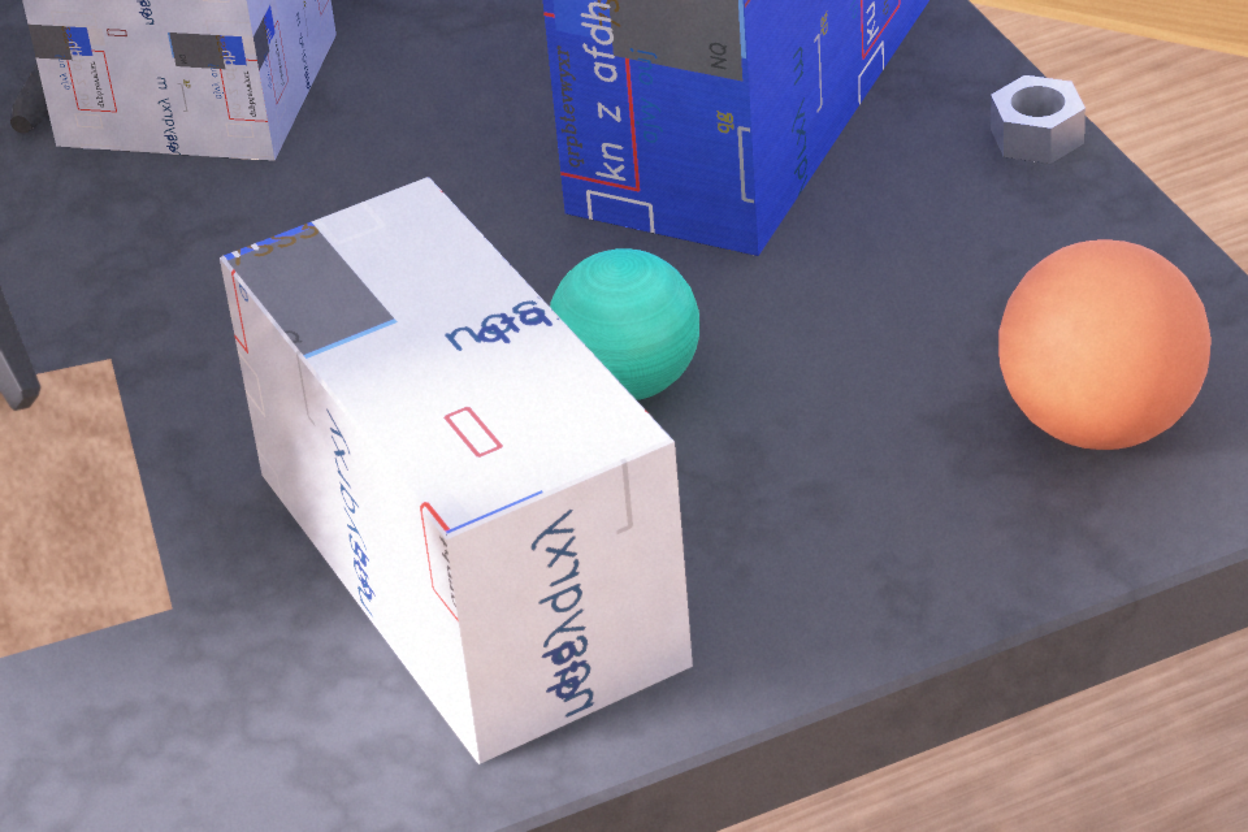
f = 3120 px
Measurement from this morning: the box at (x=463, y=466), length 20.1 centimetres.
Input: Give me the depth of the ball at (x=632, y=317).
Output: 112 centimetres
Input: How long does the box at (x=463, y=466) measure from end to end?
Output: 20.1 centimetres
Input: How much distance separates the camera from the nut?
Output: 124.5 centimetres
